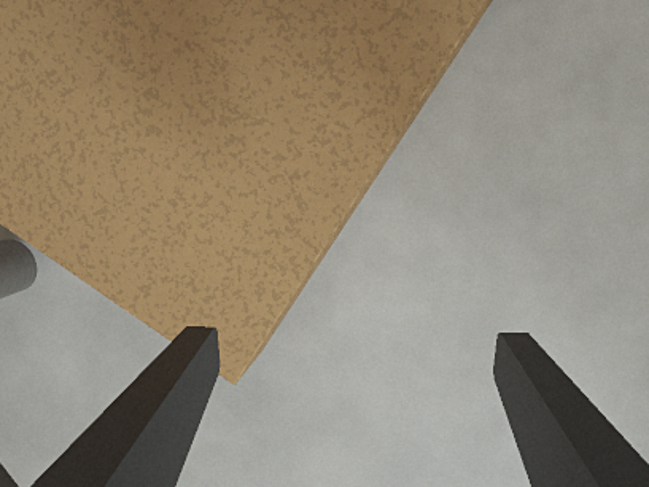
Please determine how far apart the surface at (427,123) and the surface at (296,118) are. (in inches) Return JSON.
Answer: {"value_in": 2.5}
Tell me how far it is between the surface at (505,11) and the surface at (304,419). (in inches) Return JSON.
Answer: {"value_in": 8.7}
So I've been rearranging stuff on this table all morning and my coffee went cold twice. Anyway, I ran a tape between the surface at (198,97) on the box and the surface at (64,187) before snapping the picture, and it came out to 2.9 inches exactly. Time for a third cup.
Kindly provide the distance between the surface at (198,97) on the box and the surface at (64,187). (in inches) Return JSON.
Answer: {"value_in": 2.9}
